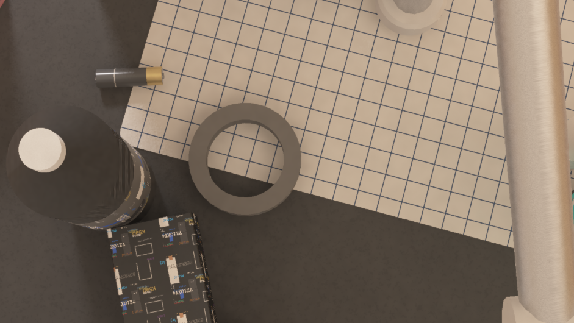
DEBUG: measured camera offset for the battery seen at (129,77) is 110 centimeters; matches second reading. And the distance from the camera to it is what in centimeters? That's 110 centimeters.
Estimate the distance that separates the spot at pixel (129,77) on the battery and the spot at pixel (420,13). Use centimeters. Straight line: 30.1 centimeters.
